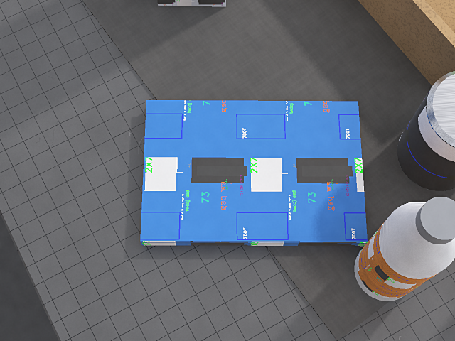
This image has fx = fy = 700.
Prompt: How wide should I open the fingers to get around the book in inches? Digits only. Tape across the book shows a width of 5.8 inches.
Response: 5.8

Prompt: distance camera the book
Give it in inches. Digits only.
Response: 26.8

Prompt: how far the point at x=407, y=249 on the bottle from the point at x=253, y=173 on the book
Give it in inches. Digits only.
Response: 7.9

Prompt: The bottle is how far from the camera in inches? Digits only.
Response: 20.6

